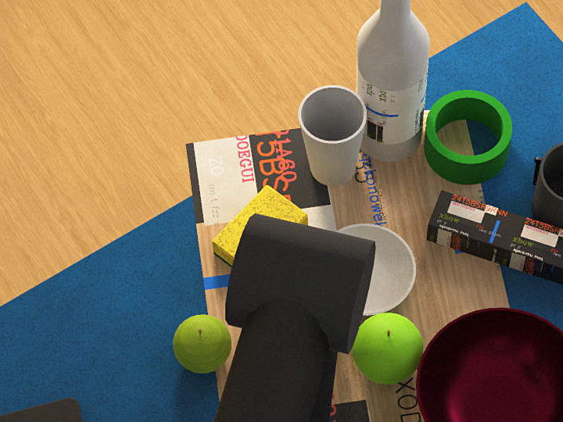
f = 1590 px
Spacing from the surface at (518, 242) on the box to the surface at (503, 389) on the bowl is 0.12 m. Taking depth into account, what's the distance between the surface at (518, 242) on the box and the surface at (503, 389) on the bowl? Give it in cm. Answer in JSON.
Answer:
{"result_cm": 12}
